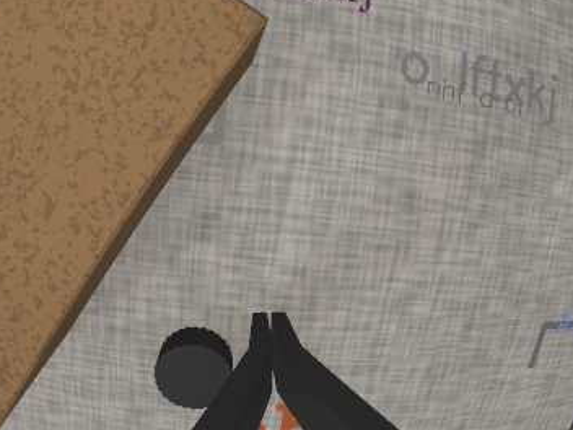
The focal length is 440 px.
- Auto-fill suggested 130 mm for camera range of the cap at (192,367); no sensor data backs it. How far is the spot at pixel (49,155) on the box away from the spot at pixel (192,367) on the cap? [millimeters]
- 85 mm
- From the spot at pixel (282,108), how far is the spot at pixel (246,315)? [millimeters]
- 66 mm
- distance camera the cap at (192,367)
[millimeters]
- 128 mm
